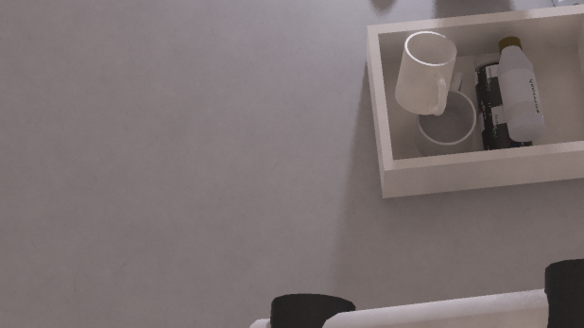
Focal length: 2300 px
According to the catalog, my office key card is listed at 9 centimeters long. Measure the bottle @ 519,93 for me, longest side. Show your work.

Depth ≈ 300.0 cm
Edge pixels: (507, 37), (529, 140)
Span in the image = √((529 - 507)² + (140 - 37)²) = 105 px
True span = depth × span in the image / focal length = 300.0 × 105 / 2300 = 13.7 cm
